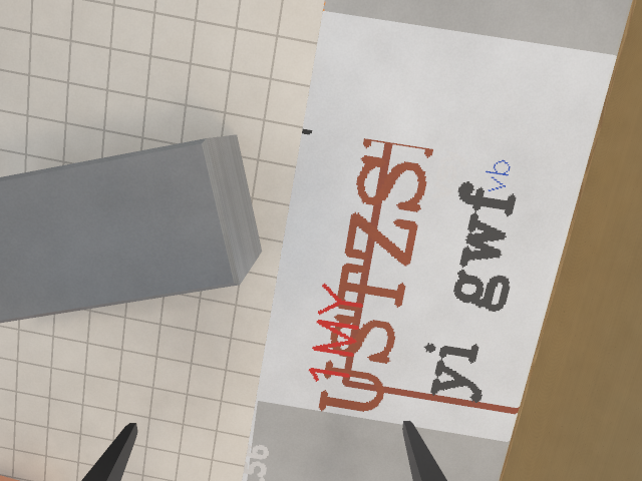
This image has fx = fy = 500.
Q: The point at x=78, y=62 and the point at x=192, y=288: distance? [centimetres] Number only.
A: 11
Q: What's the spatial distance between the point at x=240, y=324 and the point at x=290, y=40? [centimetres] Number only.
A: 12.5
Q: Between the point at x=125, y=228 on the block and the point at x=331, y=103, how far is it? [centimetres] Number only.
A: 9.5
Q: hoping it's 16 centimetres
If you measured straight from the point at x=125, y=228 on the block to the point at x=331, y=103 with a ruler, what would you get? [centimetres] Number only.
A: 9.5
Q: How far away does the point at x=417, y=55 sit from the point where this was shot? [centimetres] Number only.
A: 19.8
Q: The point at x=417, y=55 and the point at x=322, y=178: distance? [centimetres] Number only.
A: 6.2
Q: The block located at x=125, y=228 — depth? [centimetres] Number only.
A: 16.9
